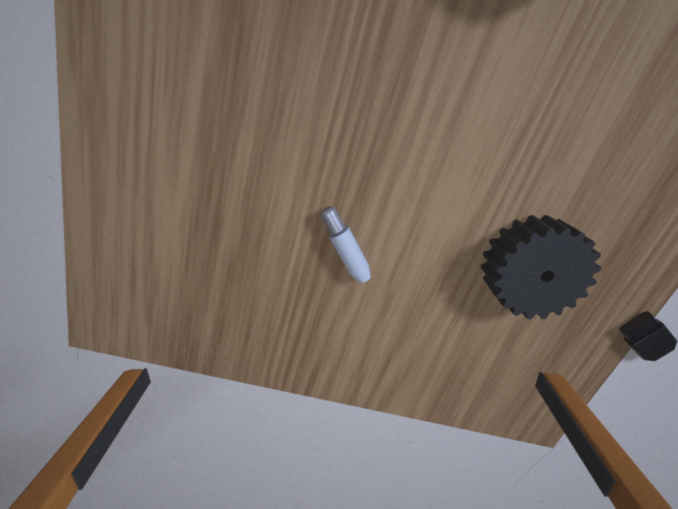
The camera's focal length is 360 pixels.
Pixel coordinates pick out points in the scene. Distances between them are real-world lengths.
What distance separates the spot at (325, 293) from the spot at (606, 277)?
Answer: 0.163 meters
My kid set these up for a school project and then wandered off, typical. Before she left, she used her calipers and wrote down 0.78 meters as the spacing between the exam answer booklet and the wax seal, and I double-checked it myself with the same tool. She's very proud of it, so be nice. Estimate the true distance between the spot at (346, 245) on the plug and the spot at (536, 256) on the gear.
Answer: 0.095 meters
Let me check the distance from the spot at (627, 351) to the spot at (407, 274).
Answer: 0.155 meters
